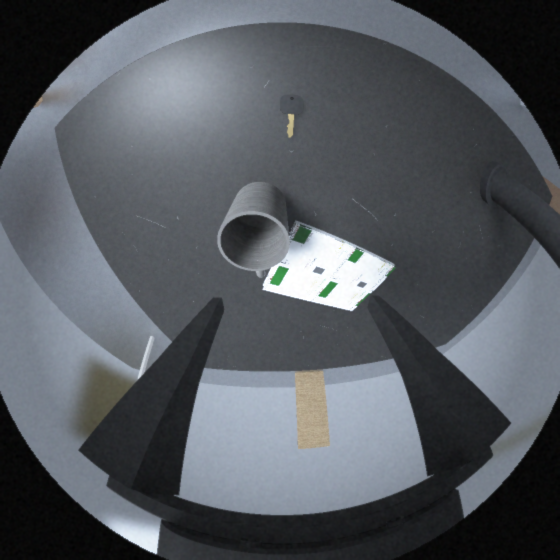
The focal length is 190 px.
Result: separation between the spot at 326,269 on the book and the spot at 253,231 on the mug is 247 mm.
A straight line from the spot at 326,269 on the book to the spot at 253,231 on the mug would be 247 mm long.
